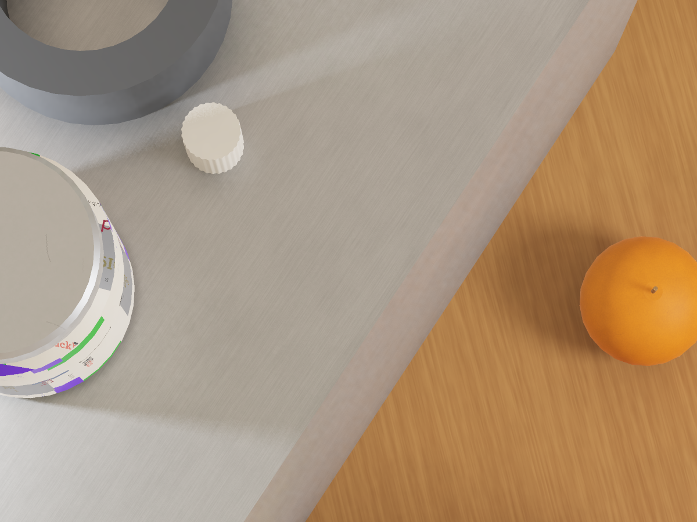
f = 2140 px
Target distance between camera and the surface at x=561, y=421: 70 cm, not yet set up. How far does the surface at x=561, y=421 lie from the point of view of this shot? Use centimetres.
128 cm
